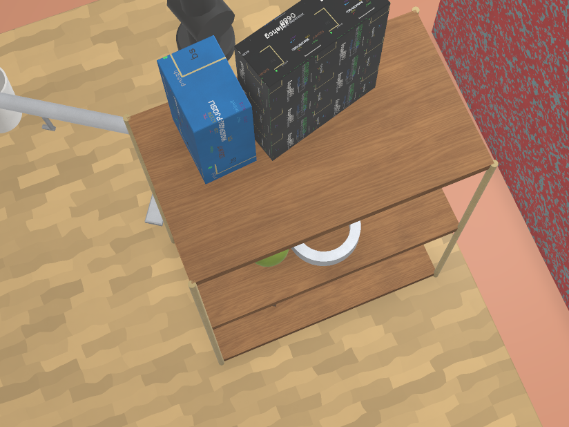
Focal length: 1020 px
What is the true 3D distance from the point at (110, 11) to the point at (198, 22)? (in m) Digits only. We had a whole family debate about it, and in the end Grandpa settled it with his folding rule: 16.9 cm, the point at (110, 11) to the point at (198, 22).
0.169

